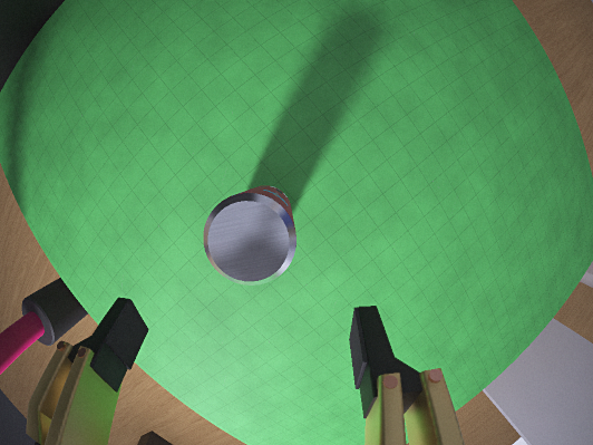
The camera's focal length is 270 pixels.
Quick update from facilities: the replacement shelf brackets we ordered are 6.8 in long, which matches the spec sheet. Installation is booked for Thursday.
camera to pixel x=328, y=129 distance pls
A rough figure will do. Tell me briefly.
I'd say 10 in.
